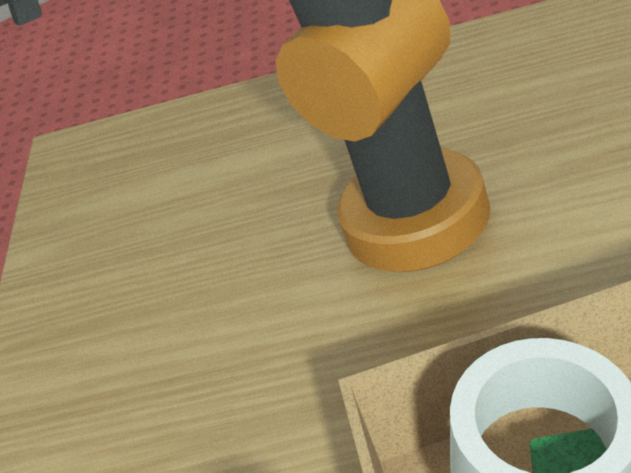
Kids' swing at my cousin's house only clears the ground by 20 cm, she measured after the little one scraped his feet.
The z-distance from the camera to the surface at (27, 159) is 296.9 cm.
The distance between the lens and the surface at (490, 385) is 78.2 cm.
